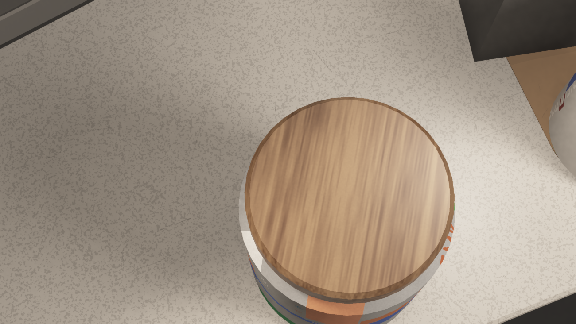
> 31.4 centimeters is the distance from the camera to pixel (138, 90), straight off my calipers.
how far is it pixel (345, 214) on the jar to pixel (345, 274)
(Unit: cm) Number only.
1.6
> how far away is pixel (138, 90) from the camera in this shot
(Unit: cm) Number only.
31.4
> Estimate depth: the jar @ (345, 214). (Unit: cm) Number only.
21.8
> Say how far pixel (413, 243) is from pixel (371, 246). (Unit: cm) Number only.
1.1
